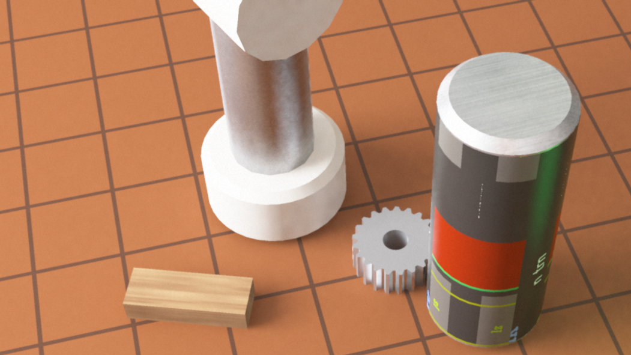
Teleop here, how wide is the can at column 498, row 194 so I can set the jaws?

51 mm

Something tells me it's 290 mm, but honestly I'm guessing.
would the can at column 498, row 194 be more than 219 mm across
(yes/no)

no

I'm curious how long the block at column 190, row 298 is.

57 mm

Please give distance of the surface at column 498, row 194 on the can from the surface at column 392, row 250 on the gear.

110 mm

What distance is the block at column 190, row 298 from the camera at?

501 mm

